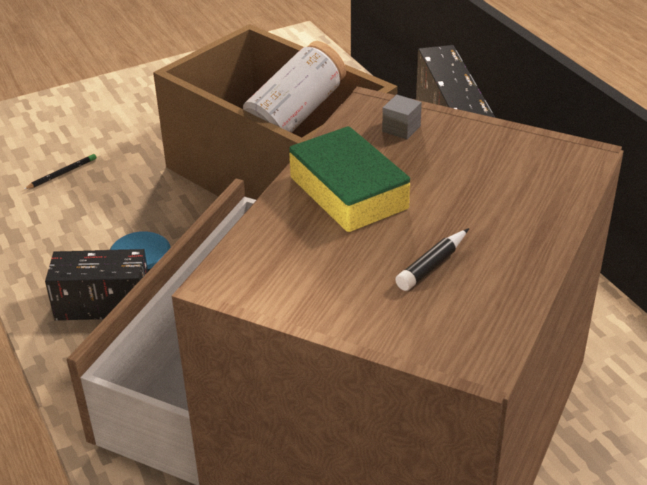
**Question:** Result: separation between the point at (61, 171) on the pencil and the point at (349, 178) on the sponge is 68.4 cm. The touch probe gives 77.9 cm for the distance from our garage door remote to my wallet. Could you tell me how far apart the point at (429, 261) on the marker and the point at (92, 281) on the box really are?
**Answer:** 49.6 cm

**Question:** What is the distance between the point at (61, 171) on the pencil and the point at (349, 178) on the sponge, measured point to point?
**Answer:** 68.4 cm

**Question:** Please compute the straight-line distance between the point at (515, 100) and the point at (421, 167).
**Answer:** 55.9 cm

